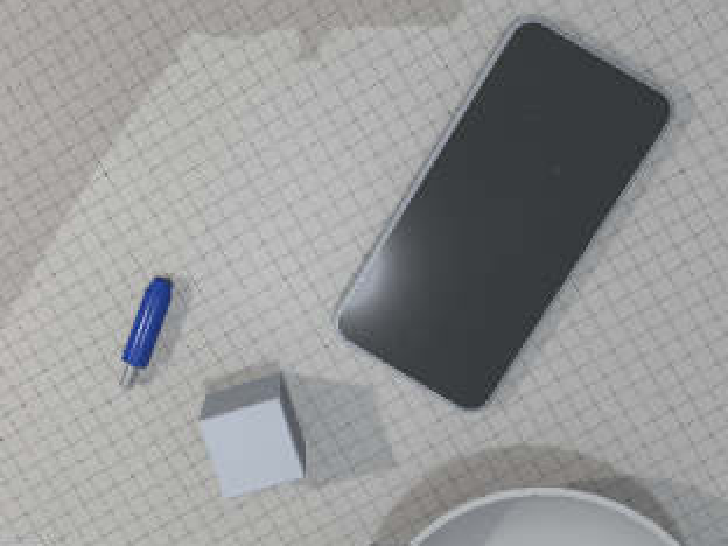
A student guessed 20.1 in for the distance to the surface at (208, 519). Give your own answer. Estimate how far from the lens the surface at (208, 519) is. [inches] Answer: Around 16.6 in
